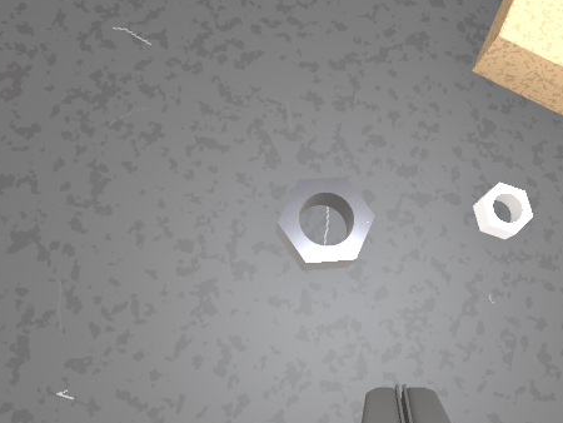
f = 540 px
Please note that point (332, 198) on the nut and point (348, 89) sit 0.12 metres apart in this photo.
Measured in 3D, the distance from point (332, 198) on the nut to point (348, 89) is 0.12 metres.
